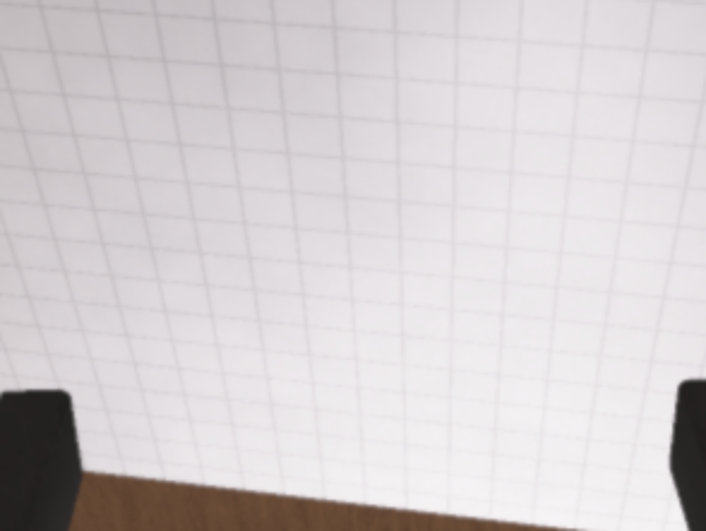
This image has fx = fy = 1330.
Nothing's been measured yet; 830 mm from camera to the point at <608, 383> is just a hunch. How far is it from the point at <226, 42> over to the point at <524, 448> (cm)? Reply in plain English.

Straight-line distance, the point at <226, 42> to the point at <524, 448>: 31.3 cm.

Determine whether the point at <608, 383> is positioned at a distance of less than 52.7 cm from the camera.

no

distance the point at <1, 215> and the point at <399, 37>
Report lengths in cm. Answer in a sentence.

The direct distance between the point at <1, 215> and the point at <399, 37> works out to 24.4 cm.

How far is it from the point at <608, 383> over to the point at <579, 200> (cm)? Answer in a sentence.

A string stretched from the point at <608, 383> to the point at <579, 200> would measure 13.7 cm.

